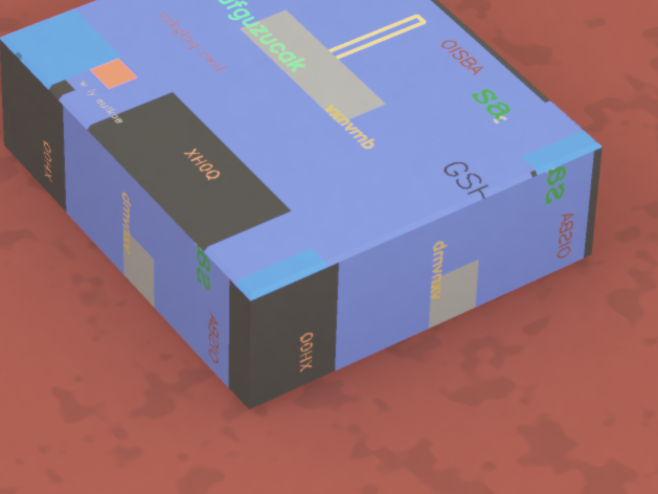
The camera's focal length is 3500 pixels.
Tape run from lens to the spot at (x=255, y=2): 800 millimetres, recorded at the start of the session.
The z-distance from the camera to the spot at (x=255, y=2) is 800 millimetres.
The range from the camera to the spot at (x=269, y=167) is 757 millimetres.
